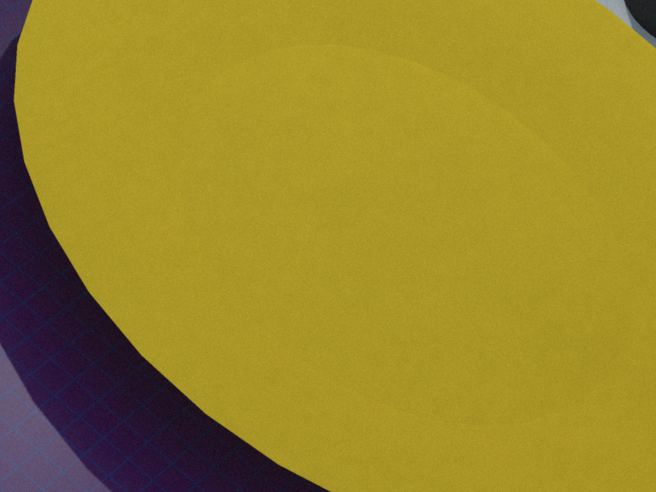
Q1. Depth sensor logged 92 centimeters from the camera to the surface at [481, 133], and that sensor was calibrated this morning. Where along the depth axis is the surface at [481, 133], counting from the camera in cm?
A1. 92

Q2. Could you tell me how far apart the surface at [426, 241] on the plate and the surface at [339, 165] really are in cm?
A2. 4.5

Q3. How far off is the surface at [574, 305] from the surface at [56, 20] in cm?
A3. 22.5

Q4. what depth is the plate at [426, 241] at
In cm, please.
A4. 86.4

